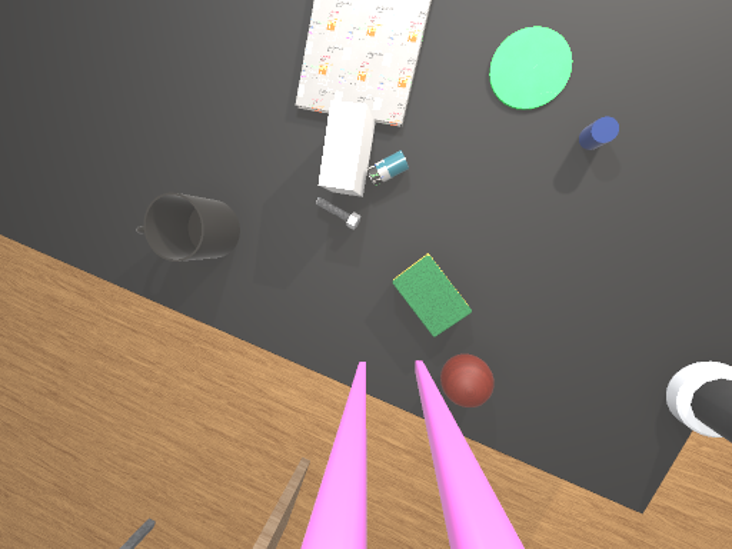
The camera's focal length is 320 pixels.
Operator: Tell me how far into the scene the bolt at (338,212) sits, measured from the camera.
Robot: 17.2 in
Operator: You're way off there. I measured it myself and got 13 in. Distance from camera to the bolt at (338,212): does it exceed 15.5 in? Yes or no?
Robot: no
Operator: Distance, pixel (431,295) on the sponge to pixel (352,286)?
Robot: 3.4 in
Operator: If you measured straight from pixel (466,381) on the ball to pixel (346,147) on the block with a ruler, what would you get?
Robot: 9.4 in
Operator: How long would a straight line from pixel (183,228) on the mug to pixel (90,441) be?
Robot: 57.8 in
